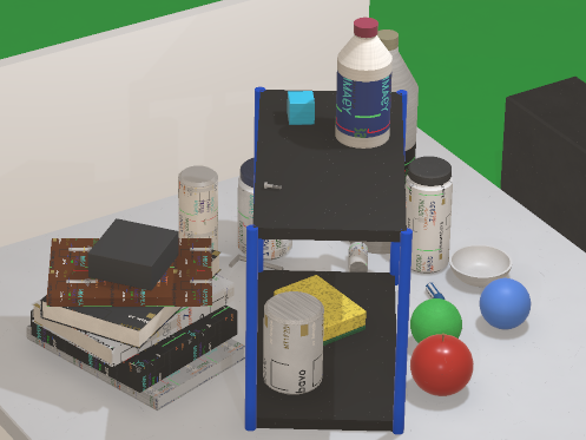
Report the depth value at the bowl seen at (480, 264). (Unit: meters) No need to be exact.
3.8m.
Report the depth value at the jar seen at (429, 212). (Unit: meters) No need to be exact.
3.8m.
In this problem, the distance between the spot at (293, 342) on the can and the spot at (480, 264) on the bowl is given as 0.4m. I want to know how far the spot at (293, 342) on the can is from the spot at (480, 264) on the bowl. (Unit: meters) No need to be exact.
0.4m.
